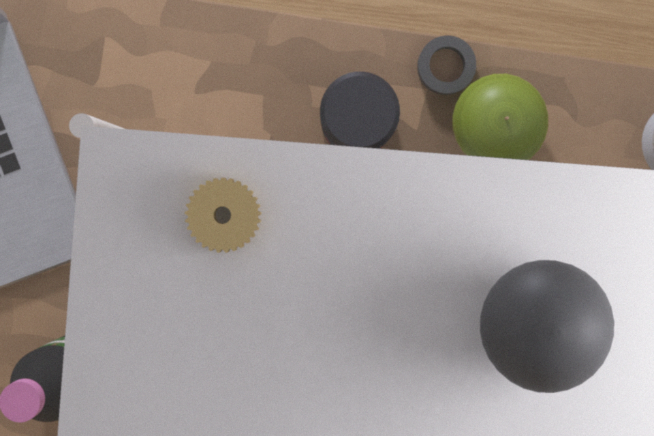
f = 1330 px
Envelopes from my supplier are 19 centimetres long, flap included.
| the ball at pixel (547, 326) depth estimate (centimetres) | 63.7 |
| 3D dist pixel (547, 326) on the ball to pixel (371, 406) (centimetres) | 11.6 |
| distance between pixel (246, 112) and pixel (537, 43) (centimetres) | 101.9 |
